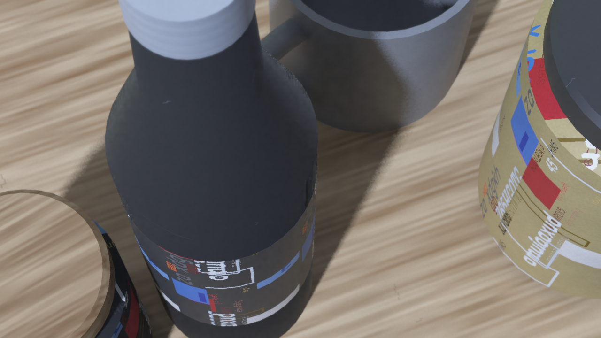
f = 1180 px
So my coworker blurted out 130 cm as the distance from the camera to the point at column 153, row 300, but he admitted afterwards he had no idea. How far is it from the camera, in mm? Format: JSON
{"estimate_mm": 457}
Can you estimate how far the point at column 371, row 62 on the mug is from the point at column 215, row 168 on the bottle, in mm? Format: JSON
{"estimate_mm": 138}
